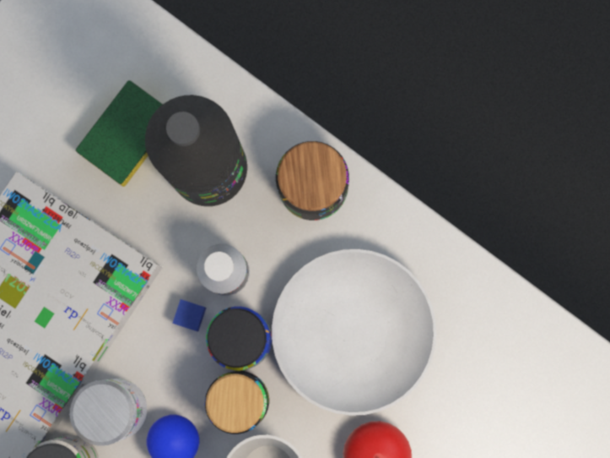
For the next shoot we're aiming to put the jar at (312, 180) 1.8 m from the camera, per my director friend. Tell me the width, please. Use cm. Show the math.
Depth ≈ 165.5 cm
Edge pixels: (276, 180), (348, 180)
Span in the image = 348 - 276 = 72 px
Focal length ≈ 1570 px
Actual span = depth × span in the image / focal length = 165.5 × 72 / 1570 = 7.6 cm
